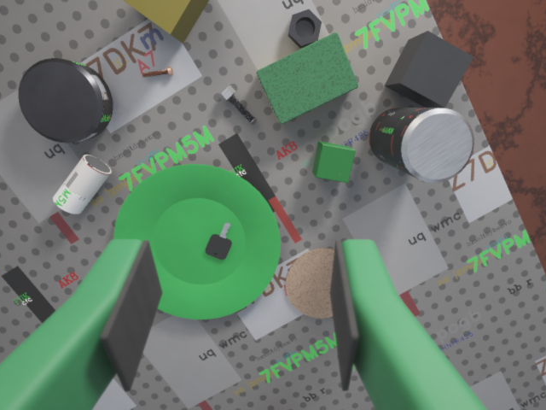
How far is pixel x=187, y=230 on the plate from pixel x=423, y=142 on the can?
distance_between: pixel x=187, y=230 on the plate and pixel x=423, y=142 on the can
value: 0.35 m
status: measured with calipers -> 0.35 m
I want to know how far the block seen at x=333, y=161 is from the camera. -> 0.51 m
